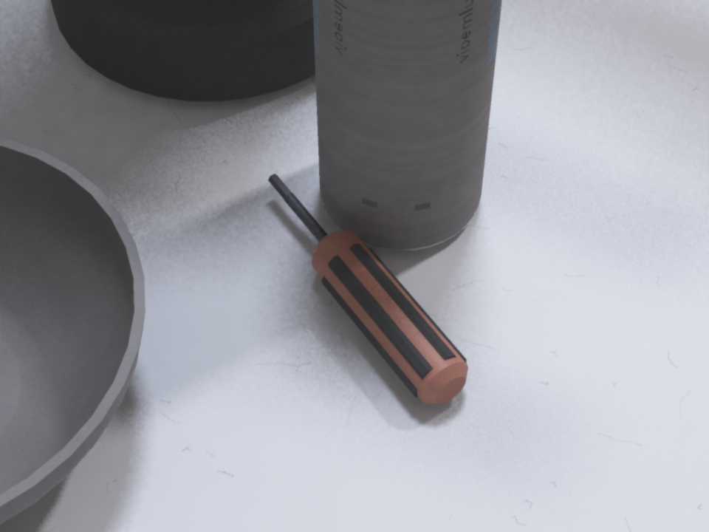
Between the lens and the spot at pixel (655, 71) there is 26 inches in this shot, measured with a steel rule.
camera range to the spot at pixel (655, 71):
26 inches.
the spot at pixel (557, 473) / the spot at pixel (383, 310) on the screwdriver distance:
4 inches.
